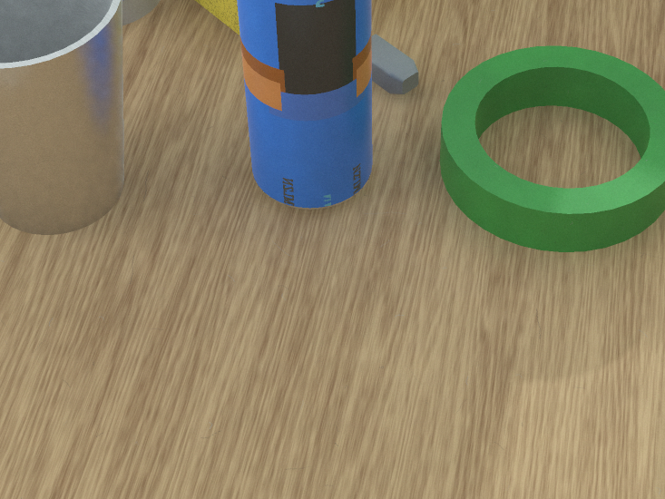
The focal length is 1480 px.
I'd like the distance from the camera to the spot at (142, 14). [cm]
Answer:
That's 73.2 cm.
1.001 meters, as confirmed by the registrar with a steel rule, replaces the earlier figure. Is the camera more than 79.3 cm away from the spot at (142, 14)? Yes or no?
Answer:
Yes
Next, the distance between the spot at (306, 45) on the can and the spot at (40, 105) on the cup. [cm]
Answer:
Straight line: 14.3 cm.
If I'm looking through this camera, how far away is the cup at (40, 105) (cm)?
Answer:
The camera is 78 cm from the cup at (40, 105).
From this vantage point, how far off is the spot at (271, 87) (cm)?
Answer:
The camera is 80.8 cm from the spot at (271, 87).
